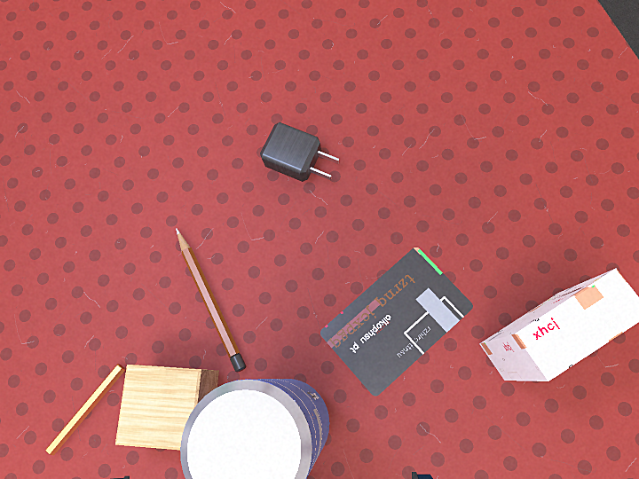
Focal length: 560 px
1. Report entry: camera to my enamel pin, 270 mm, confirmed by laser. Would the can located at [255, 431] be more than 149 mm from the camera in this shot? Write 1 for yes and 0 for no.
1
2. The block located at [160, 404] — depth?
about 313 mm
